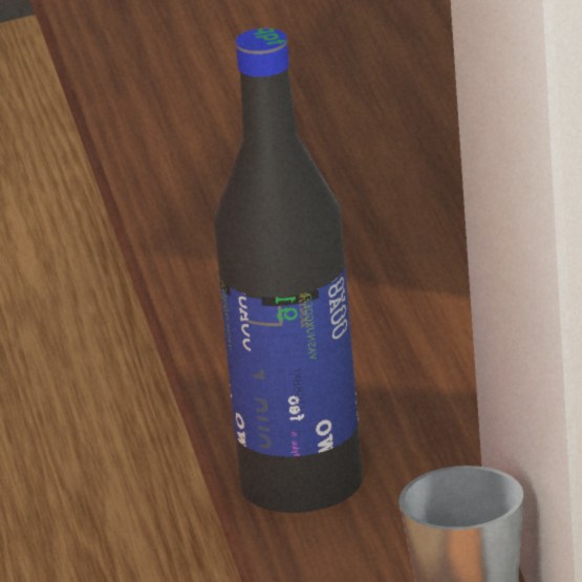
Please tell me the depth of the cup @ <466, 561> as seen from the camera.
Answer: 2.57 metres
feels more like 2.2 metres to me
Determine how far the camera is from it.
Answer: 2.57 metres
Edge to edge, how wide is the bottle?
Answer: 0.07 metres
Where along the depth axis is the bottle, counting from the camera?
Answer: 2.71 metres
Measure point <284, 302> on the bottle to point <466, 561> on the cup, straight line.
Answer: 0.23 metres
